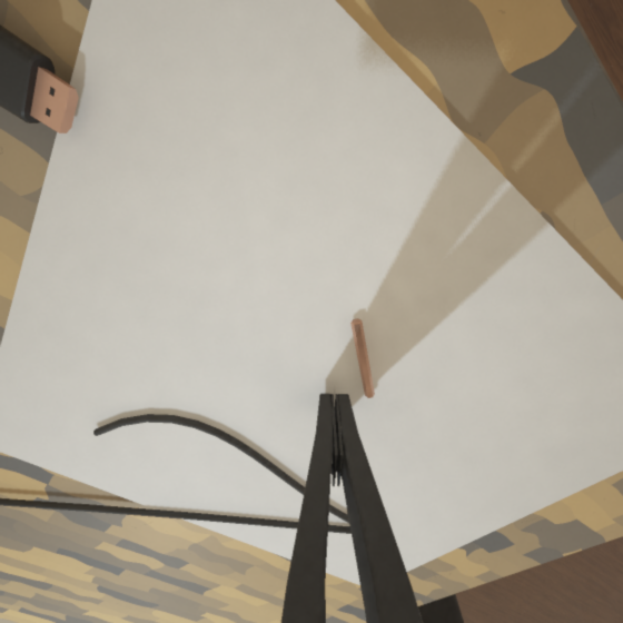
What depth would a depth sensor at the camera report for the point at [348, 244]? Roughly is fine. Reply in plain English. Along the camera's viewing axis, the point at [348, 244] is 11 cm out.
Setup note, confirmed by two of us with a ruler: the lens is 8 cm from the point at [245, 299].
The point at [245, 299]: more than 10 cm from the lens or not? no
